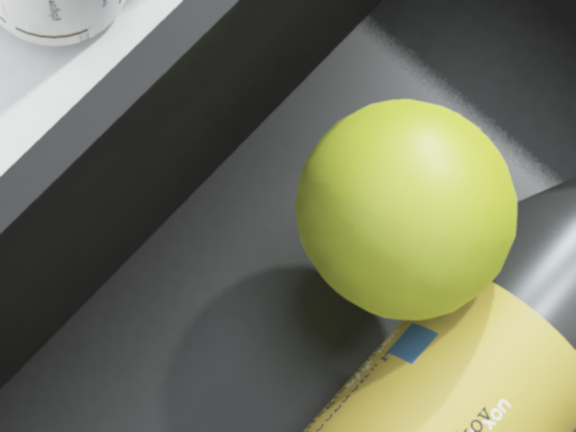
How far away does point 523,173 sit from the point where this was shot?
23.8 inches
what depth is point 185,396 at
22.3 inches
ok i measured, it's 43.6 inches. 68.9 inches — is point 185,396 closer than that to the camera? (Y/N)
Y
